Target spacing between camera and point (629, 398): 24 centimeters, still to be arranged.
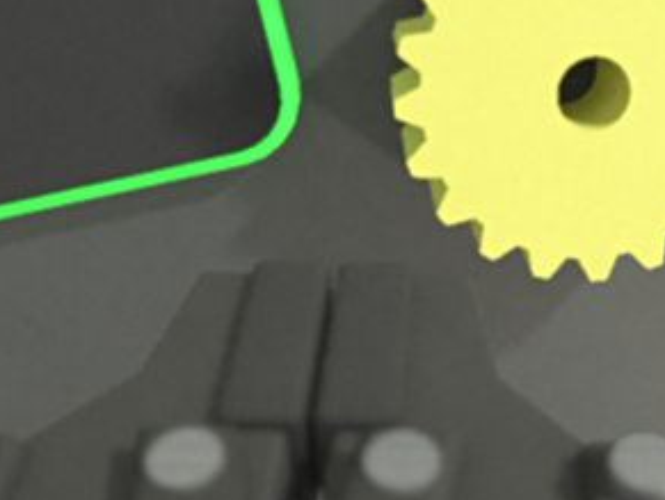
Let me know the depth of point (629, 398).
17.7 centimeters
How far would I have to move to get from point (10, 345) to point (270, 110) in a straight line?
6 centimeters
